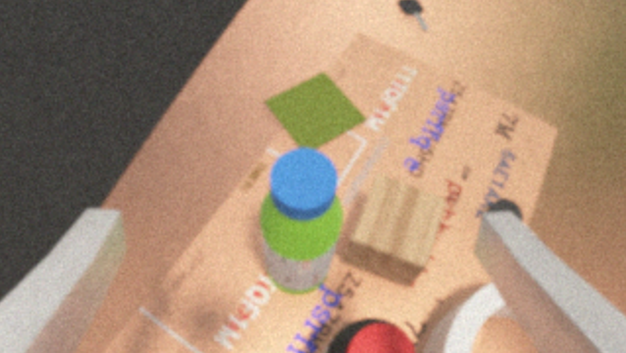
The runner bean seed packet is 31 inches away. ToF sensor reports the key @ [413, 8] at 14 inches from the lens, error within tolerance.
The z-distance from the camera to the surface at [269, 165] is 11.2 inches.
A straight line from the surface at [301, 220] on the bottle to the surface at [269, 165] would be 4.7 inches long.
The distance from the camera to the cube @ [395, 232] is 8.9 inches.
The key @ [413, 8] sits 14 inches from the camera.
